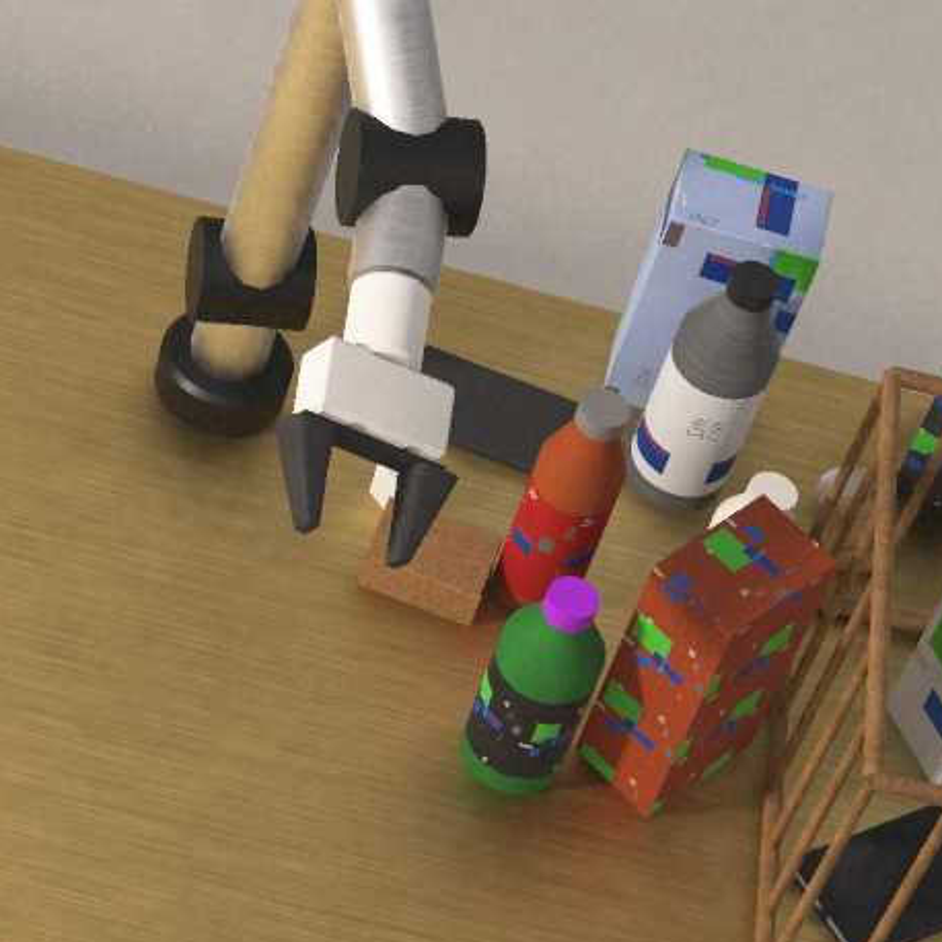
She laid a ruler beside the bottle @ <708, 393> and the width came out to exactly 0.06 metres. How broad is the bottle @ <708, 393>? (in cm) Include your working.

Physical size = 6.0 cm (as stated)
There's nothing to calculate: the width is 6.0 cm.
